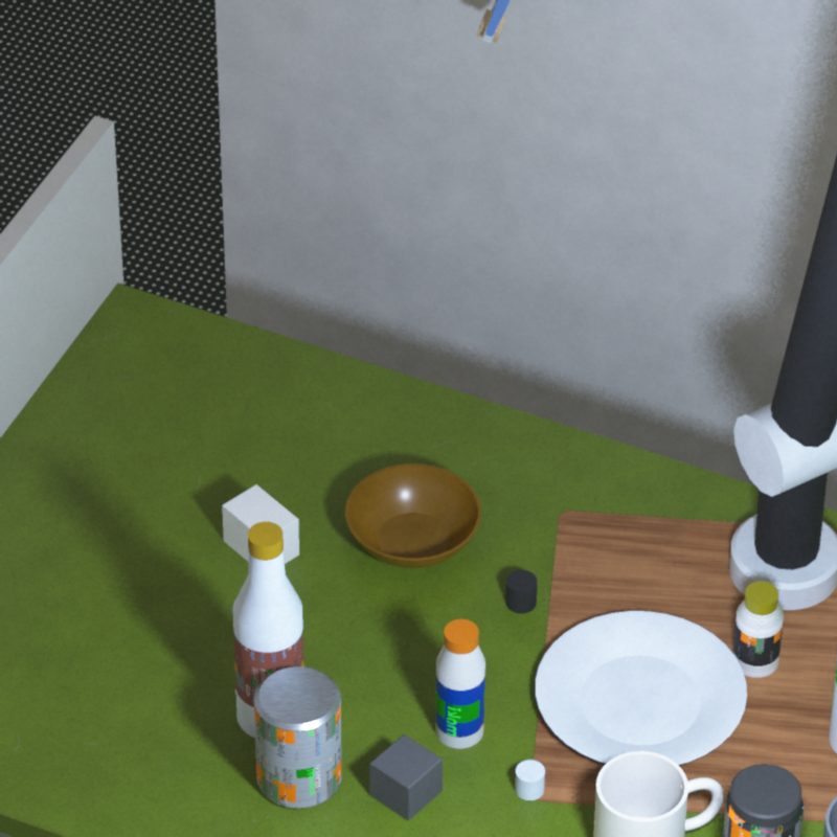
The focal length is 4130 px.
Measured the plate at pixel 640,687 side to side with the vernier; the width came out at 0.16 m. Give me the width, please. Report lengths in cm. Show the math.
Actual size ≈ 16.0 cm (your figure)
There's nothing to calculate: the width is 16.0 cm.
